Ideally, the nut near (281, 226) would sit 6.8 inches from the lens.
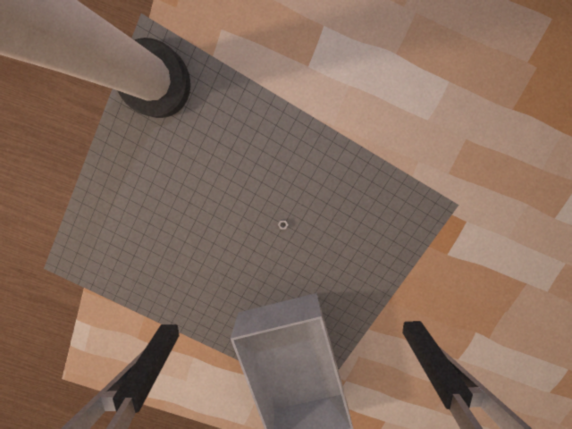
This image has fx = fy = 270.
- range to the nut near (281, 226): 15.2 inches.
